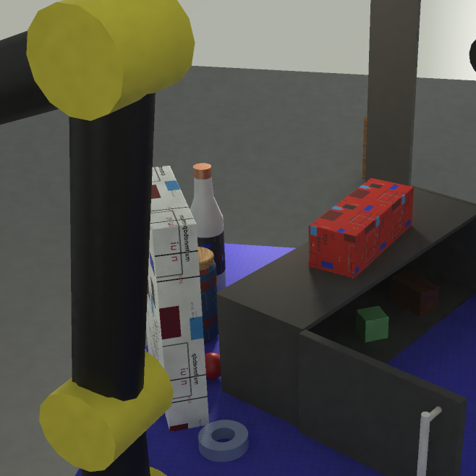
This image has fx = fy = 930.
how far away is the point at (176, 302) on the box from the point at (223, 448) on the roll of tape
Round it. 20 cm
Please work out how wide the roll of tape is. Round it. 6 cm
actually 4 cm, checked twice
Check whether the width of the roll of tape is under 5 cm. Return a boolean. true
